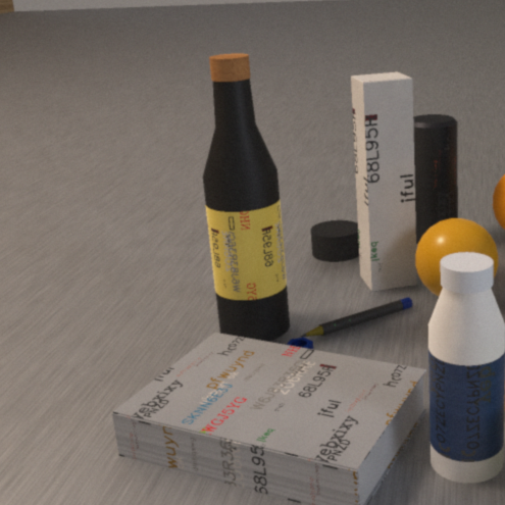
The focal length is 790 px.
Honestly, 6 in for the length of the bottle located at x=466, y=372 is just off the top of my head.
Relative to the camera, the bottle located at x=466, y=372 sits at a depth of 18 in.
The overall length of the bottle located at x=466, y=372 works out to 5 in.
